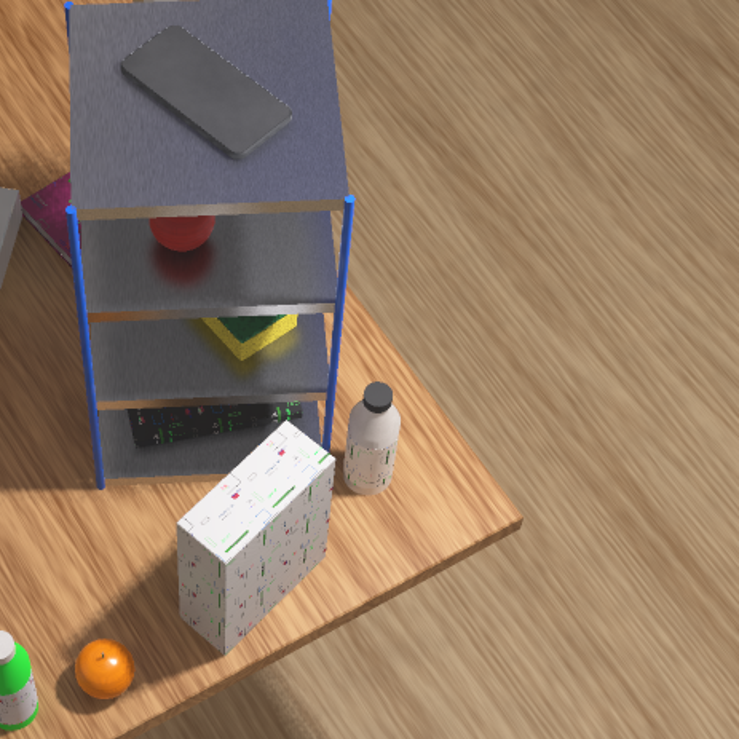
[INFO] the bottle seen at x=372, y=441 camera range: 1.92 m
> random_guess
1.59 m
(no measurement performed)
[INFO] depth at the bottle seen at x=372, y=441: 1.92 m
